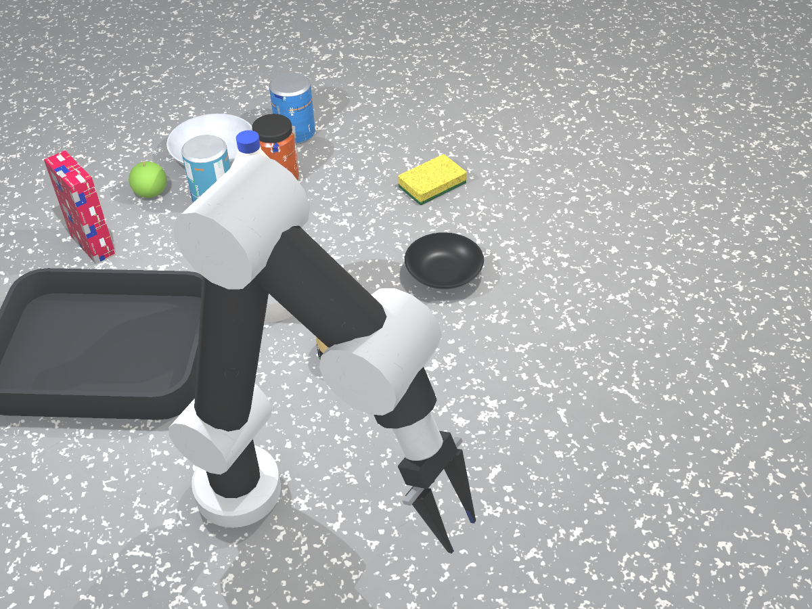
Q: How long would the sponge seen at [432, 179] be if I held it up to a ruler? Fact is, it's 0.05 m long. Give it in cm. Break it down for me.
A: Actual size ≈ 5.0 cm (as stated)
There's nothing to calculate: the length is 5.0 cm.
